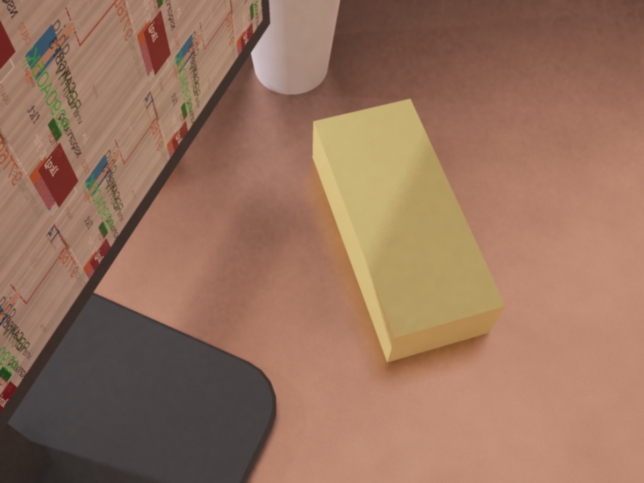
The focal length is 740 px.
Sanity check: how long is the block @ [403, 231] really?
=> 141 mm
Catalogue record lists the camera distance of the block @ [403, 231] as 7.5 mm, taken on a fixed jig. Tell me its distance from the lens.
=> About 391 mm, going by the photo. Is 7.5 mm a typo?
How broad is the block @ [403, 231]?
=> 66 mm
